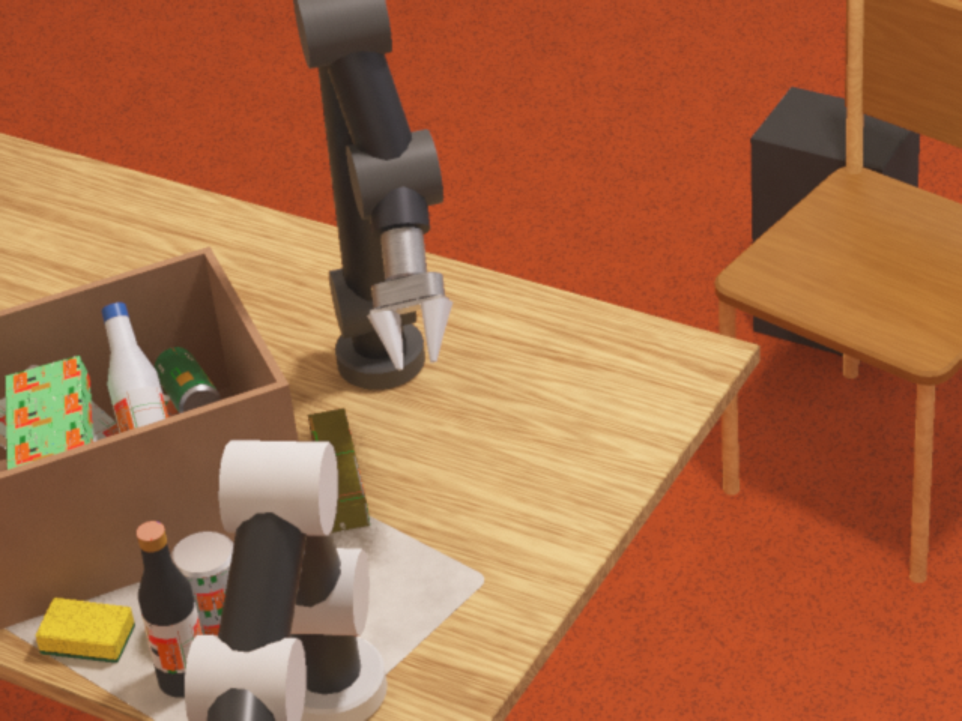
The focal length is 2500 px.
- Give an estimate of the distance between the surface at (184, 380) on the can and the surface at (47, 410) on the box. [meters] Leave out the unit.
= 0.18
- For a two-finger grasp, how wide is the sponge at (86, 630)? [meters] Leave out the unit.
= 0.07
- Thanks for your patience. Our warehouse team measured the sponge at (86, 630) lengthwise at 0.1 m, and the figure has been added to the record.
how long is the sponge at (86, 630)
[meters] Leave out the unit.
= 0.1
